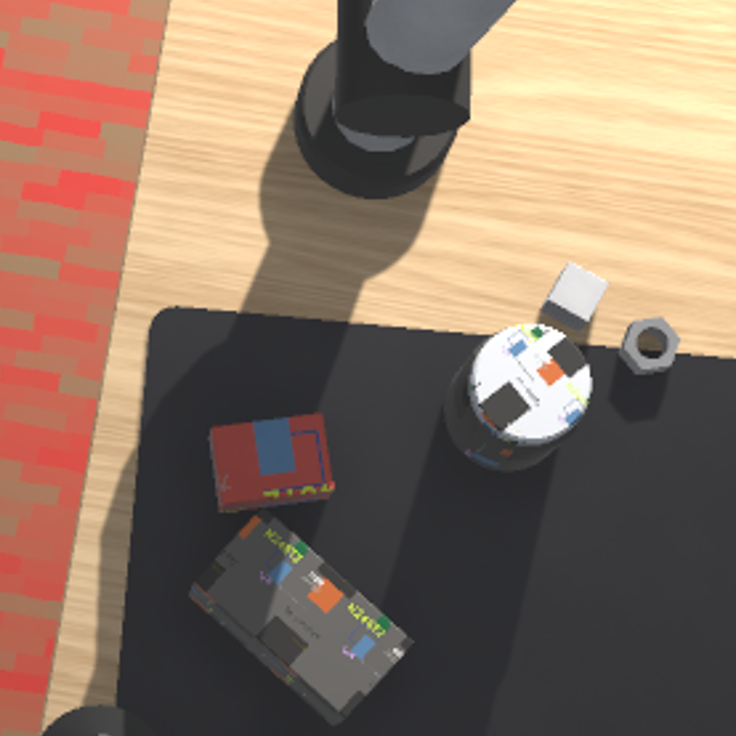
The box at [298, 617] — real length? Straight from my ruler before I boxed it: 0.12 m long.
The answer is 0.12 m.
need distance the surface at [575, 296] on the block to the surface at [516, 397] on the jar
0.11 m
